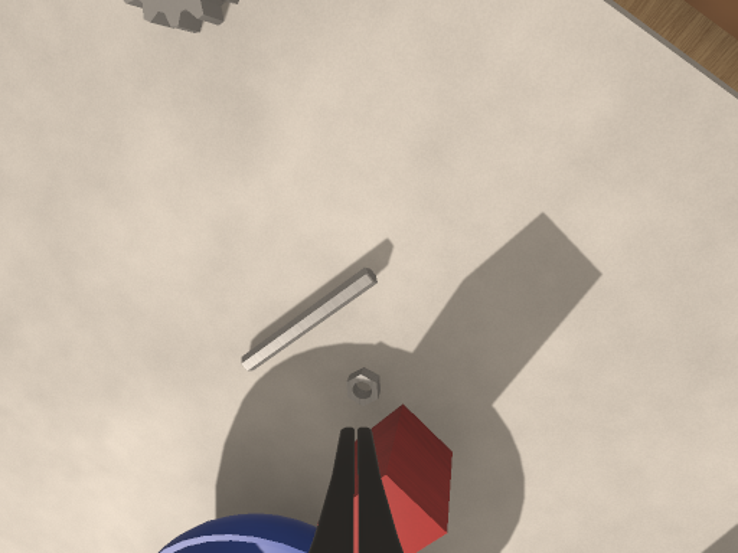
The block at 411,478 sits 7 inches from the camera.
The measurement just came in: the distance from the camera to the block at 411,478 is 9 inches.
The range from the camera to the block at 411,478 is 9 inches.
